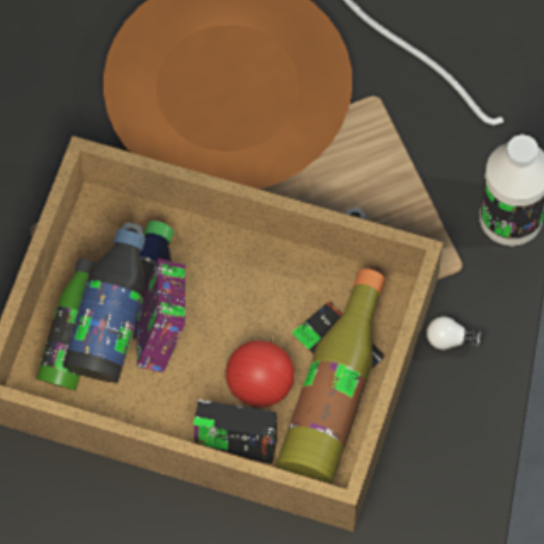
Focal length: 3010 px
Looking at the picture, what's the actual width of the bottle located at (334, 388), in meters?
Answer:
0.06 meters
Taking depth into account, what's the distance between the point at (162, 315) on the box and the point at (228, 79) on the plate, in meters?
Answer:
0.37 meters
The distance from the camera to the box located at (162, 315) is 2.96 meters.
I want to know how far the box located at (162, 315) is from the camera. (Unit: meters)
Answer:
2.96 meters
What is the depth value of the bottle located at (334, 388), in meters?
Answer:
3.01 meters
